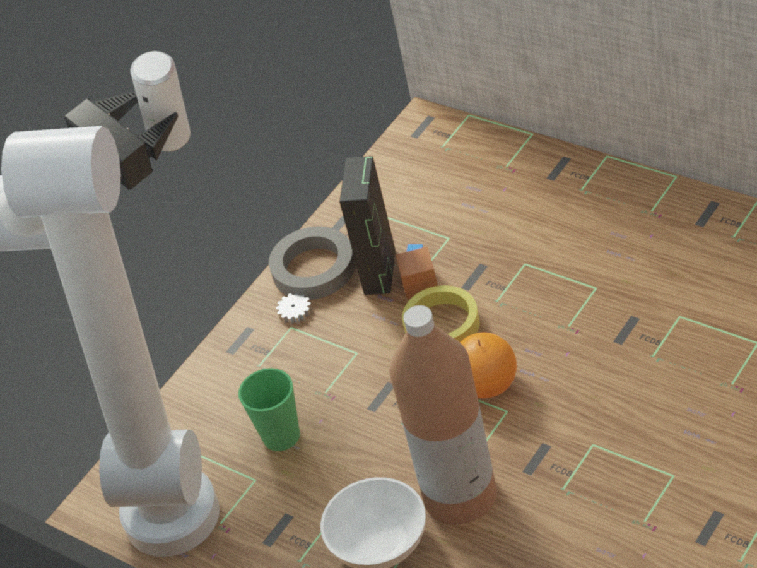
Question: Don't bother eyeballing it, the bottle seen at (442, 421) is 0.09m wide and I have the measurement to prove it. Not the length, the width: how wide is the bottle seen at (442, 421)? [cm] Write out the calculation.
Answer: Physical span = 9.0 cm, as given
There's nothing to calculate: the width is 9.0 cm.
